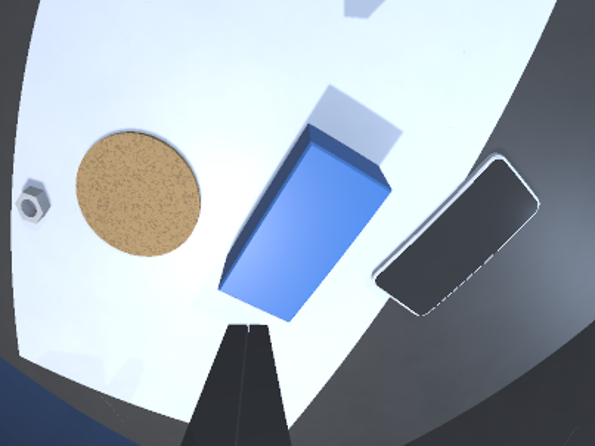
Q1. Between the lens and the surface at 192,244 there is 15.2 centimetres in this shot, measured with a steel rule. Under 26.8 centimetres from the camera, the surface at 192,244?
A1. Yes

